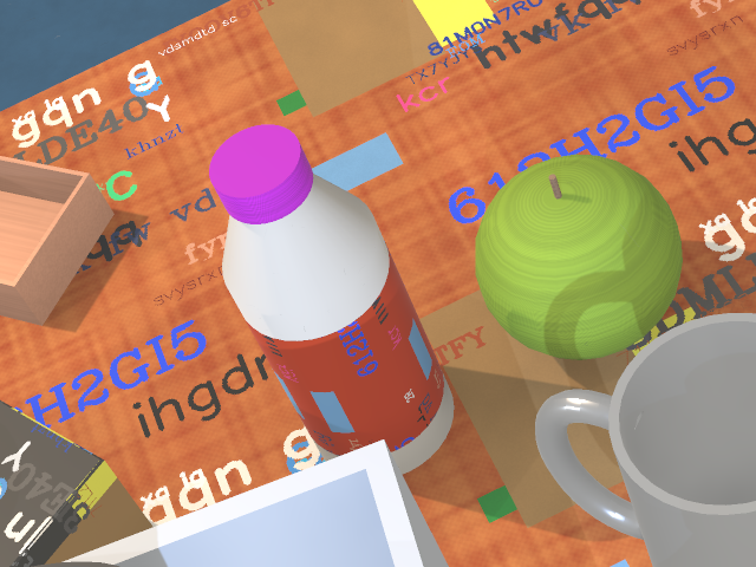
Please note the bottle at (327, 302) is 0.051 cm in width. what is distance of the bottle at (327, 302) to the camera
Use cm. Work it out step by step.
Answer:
0.051 cm can't be right, so I'll go by the picture.
Actual size ≈ 5.1 cm
Edges: (255, 336), (395, 266)
Size in the image = sqrt((395 - 255)^2 + (336 - 266)^2) = 157 px
Focal length ≈ 1820 px
Distance from the camera = focal length * actual size / size in the image = 1820 * 5.1 / 157 = 59.1 cm
